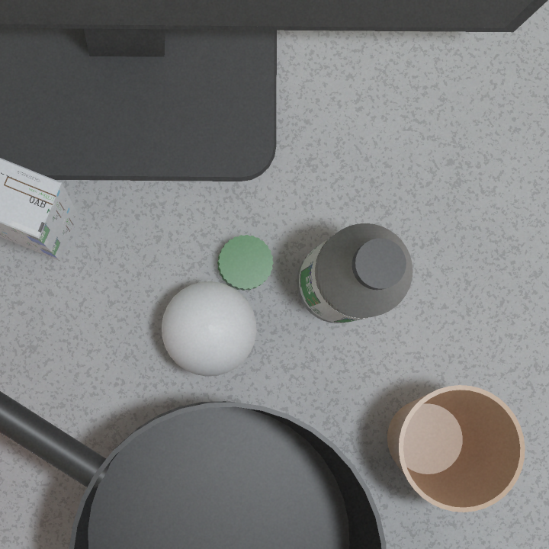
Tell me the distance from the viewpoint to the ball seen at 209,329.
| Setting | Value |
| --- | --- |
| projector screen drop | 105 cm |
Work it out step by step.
True span: about 6.4 cm
Edges: (162, 329), (255, 329)
Span in the image = 255 - 162 = 93 px
Focal length: about 1220 px
Distance from the camera = focal length * true span / span in the image = 1220 * 6.4 / 93 = 84.0 cm
